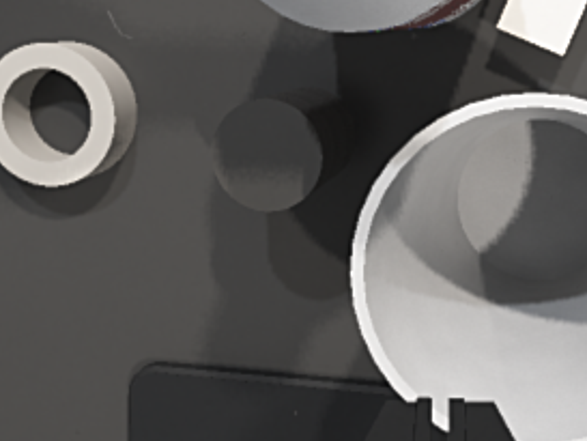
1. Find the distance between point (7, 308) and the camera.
40.1 cm
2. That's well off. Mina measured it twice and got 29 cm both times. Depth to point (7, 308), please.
29 cm
